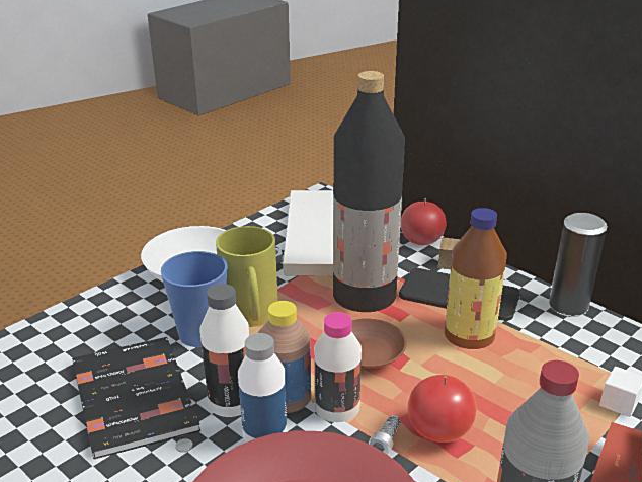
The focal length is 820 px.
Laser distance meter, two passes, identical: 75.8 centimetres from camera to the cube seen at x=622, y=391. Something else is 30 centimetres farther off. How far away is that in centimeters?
That would be 105.8 centimetres.
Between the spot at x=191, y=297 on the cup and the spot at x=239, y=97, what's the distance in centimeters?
Straight line: 245 centimetres.
